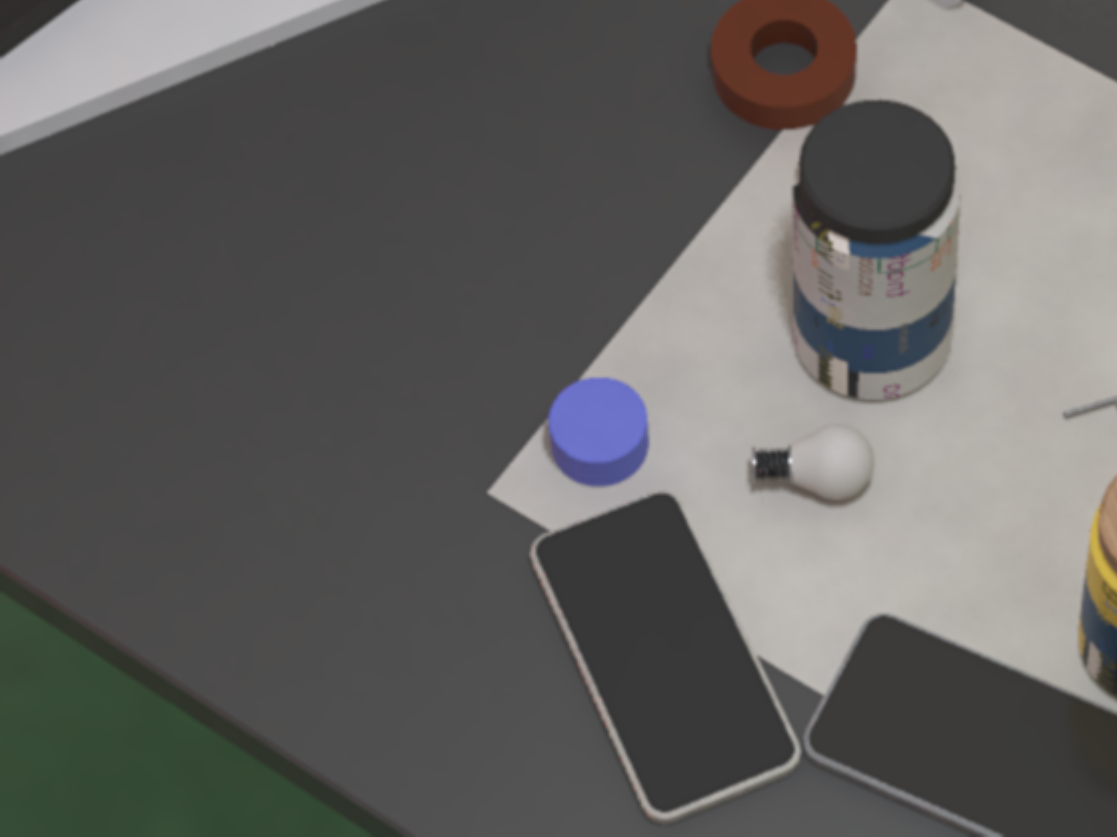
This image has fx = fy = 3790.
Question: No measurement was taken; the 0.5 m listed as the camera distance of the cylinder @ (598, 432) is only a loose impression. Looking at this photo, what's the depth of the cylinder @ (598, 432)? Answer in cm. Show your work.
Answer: Actual size ≈ 4.3 cm
Endpoints: (549, 437), (647, 427)
Apparent size = √((647 - 549)² + (437 - 427)²) = 99 px
Distance from the camera = focal length · actual size / apparent size = 3790 · 4.3 / 99 = 164.6 cm
